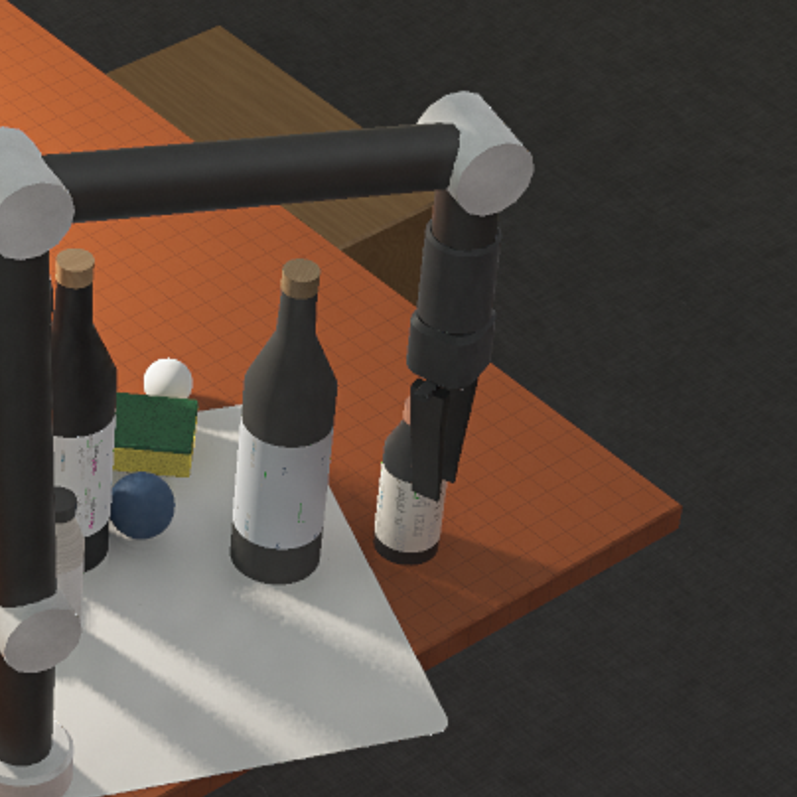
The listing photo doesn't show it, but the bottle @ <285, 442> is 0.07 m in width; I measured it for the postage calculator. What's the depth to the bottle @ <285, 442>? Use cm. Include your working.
True size = 7.0 cm (given)
Edges: (240, 417), (333, 425)
Apparent size = sqrt((333 - 240)^2 + (425 - 417)^2) = 93 px
Focal length: about 3720 px
Distance = focal length * true size / apparent size = 3720 * 7.0 / 93 = 280.0 cm
